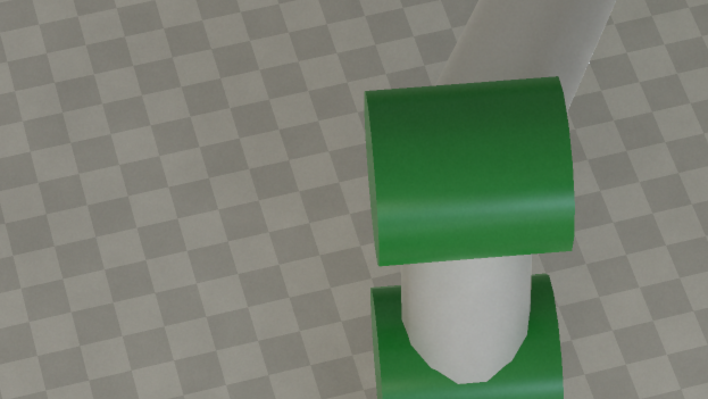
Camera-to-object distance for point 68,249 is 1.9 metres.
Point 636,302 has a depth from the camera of 1.9 metres.
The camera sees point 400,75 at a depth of 2 metres.
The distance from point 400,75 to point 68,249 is 0.3 metres.
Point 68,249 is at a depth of 1.9 metres.
